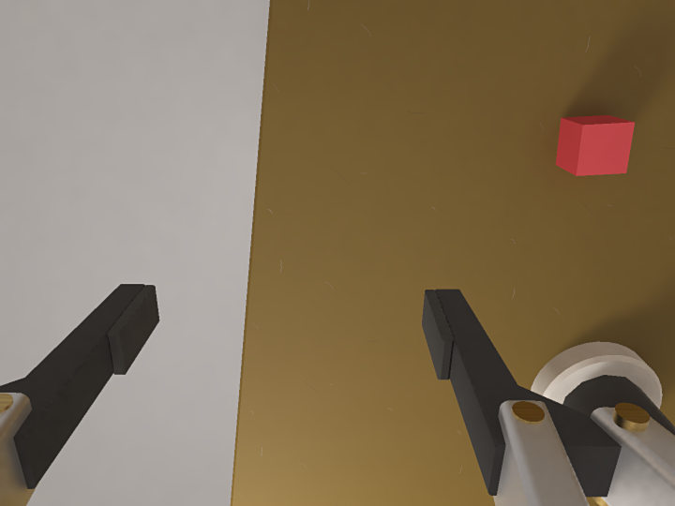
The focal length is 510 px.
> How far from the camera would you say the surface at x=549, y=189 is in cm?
That's 33 centimetres.
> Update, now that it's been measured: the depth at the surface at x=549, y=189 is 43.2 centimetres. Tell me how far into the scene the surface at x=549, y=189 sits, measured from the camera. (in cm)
43.2 centimetres, as you mentioned.
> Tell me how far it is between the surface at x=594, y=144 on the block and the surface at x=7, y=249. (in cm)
170.1 centimetres
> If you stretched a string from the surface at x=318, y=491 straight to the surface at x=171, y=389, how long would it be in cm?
Straight line: 137.2 centimetres.
